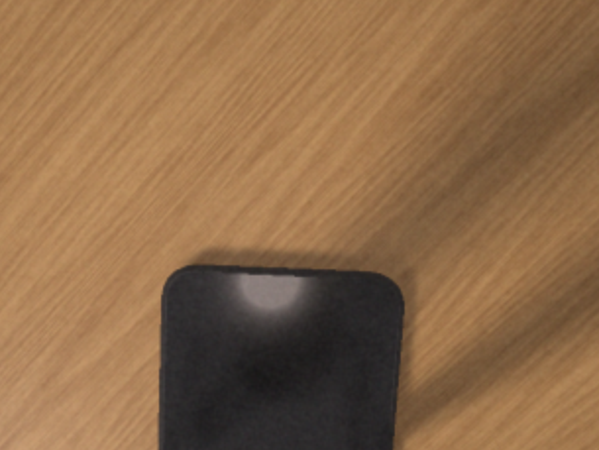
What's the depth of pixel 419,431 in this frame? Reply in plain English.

Relative to the camera, pixel 419,431 sits at a depth of 0.165 m.

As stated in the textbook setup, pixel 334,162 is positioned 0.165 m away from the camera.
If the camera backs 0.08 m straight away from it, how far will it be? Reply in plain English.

That would be 0.245 m.

